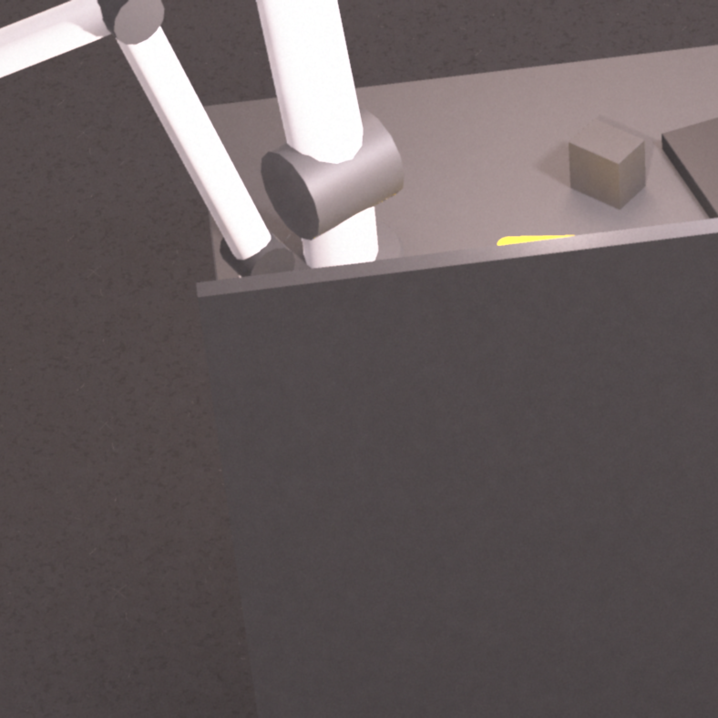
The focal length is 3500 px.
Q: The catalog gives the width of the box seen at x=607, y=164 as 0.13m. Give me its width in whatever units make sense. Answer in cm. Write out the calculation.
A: Physical size = 13.0 cm (from the question)
There's nothing to calculate: the width is 13.0 cm.
